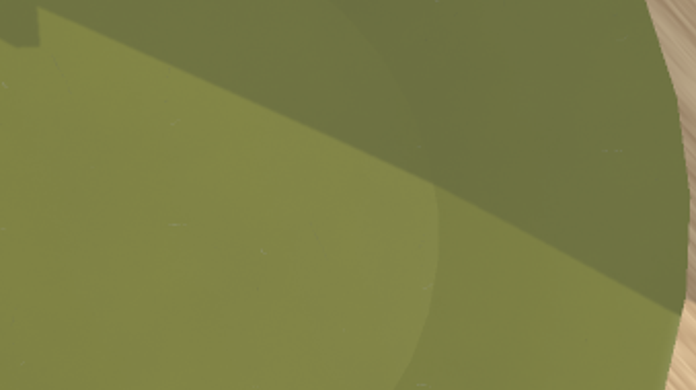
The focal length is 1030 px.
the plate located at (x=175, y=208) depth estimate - 257 mm
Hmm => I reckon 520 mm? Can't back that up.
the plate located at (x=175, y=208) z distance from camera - 257 mm
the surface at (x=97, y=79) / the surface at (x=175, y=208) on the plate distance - 37 mm
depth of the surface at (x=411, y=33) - 246 mm
